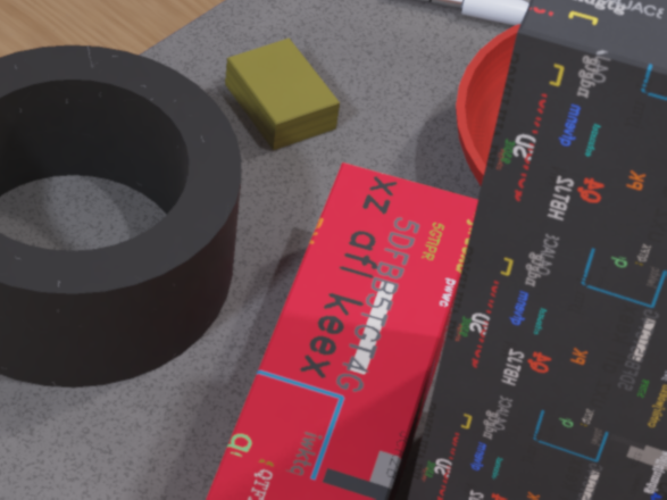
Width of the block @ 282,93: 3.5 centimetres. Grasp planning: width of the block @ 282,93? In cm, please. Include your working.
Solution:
Actual size ≈ 3.5 cm, as given
No estimate is needed, so the answer is 3.5 cm.
